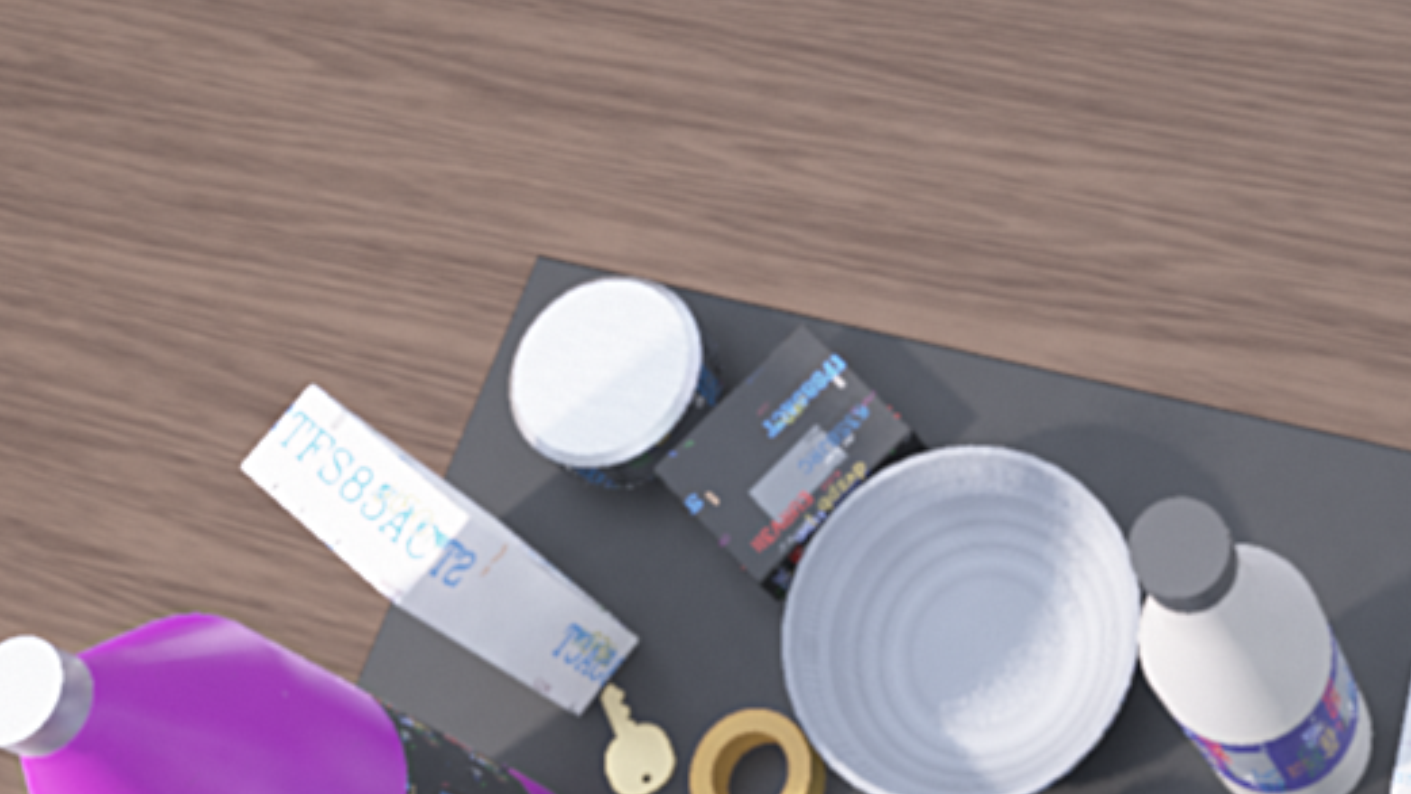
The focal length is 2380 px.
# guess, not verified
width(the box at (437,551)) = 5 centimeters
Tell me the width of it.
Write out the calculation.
Distance ≈ 83.2 cm
Edges: (398, 605), (476, 507)
Apparent size = √((476 − 398)² + (605 − 507)²) = 125 px
Real size = distance × apparent size / focal length = 83.2 × 125 / 2380 = 4.4 cm
